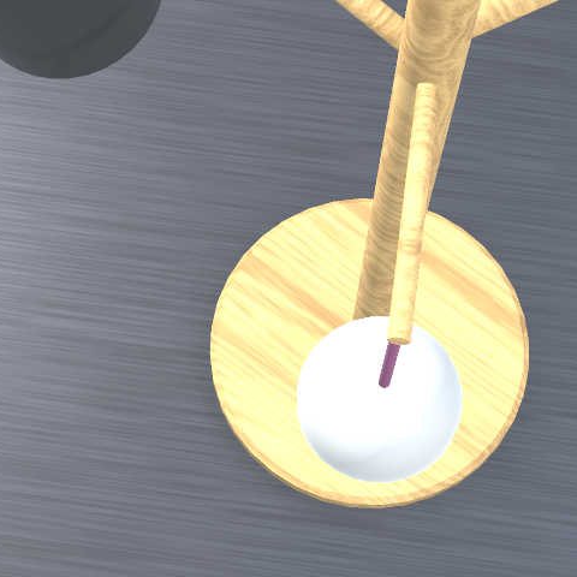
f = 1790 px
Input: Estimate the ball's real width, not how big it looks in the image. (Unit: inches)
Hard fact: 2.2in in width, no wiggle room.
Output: 2.2in
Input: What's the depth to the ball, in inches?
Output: around 23.3in
